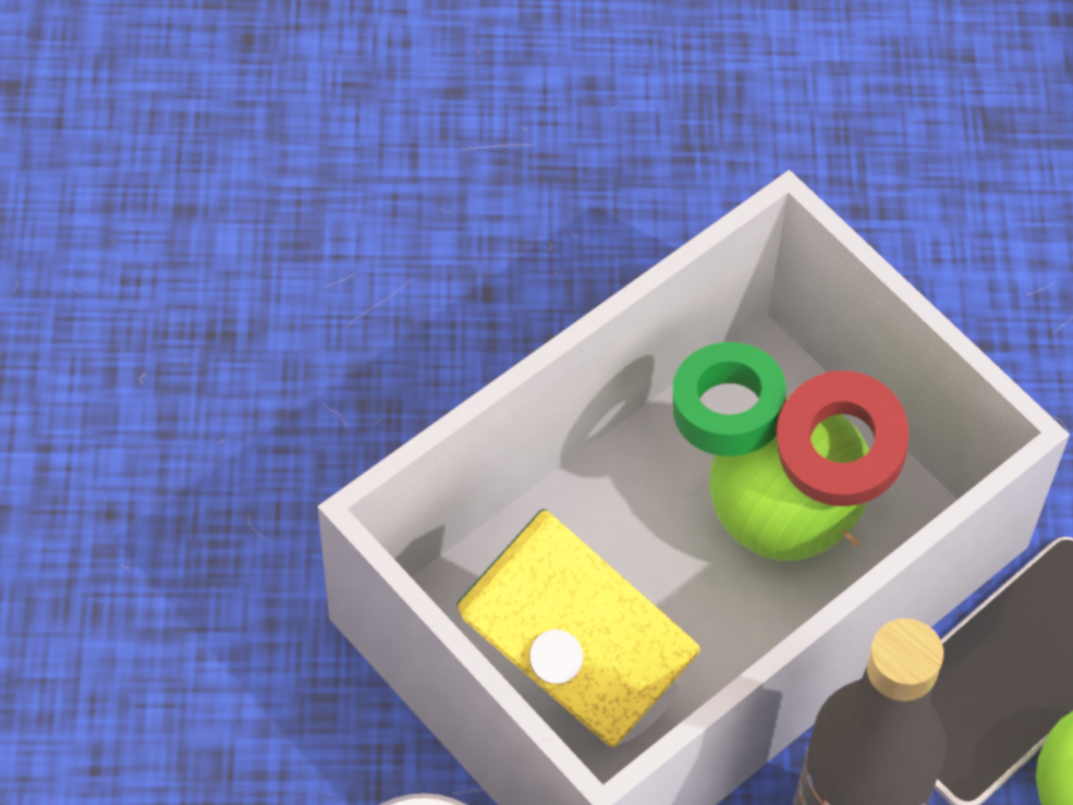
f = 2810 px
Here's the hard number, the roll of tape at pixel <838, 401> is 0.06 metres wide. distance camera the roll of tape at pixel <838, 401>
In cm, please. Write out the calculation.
True span ≈ 6.0 cm (given)
Edge pixels: (778, 438), (907, 438)
Span in the image = 907 - 778 = 129 px
Depth = focal length * true span / span in the image = 2810 * 6.0 / 129 = 130.7 cm
